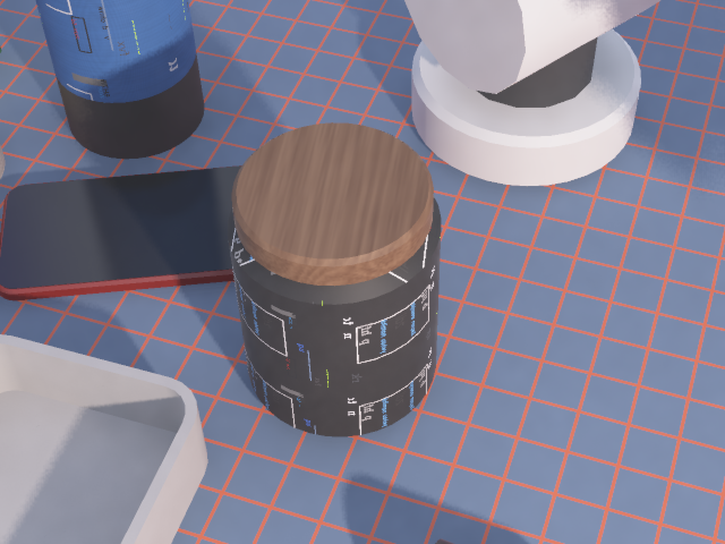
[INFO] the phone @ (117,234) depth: 24.7 inches
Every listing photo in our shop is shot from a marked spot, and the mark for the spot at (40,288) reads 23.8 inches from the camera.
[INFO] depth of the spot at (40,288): 23.8 inches
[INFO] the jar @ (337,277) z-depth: 18.6 inches
